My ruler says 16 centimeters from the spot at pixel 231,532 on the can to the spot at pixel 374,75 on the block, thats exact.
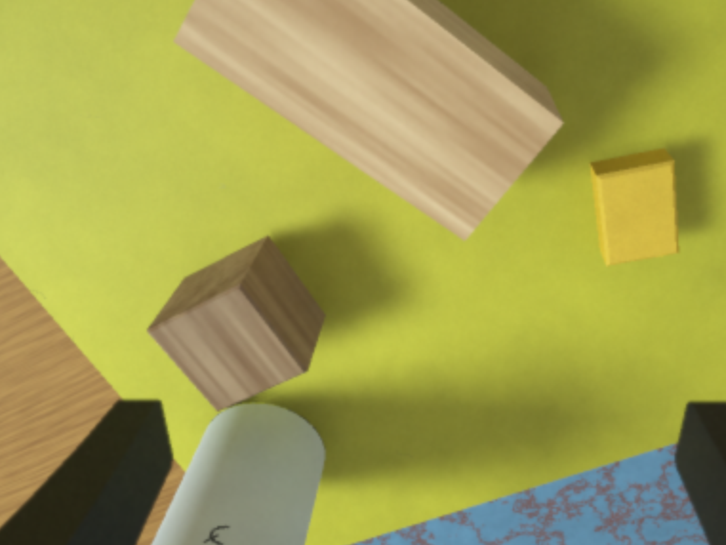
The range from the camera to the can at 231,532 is 24 centimeters.
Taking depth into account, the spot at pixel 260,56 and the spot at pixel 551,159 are 11 centimeters apart.
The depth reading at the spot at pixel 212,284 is 25 centimeters.
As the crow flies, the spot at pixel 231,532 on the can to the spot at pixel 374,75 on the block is 16 centimeters.
